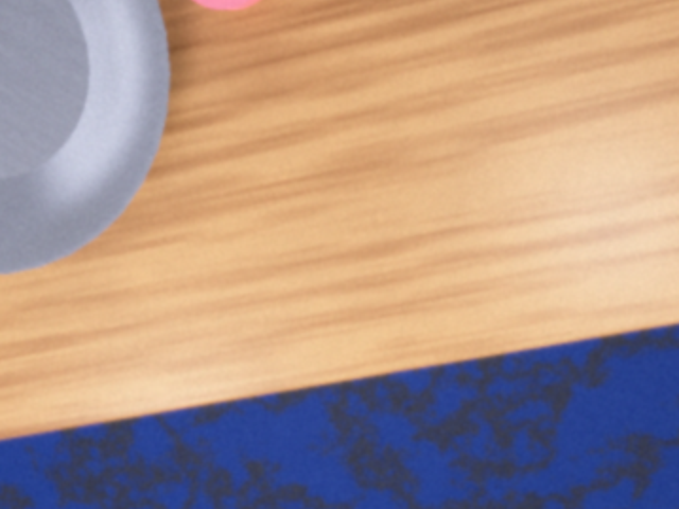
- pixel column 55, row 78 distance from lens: 0.358 m
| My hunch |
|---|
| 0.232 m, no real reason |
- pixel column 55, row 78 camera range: 0.358 m
